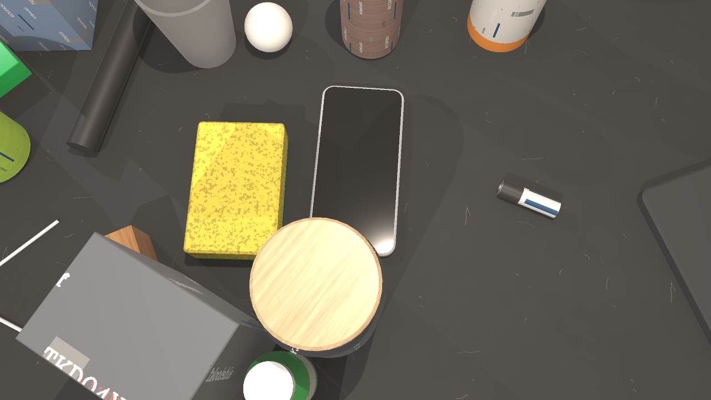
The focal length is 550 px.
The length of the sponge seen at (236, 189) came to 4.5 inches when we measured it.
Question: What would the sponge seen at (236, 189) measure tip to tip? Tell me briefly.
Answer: 4.5 inches end to end.

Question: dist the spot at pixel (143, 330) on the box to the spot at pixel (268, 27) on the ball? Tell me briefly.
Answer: Straight line: 11.4 inches.

